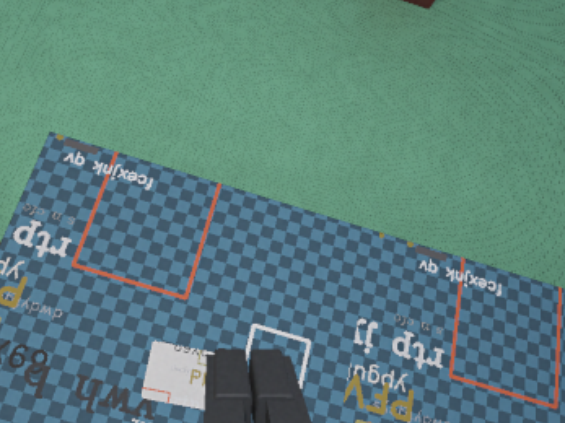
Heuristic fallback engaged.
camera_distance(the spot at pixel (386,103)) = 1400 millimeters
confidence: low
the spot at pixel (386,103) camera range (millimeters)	1591
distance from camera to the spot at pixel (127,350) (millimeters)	376
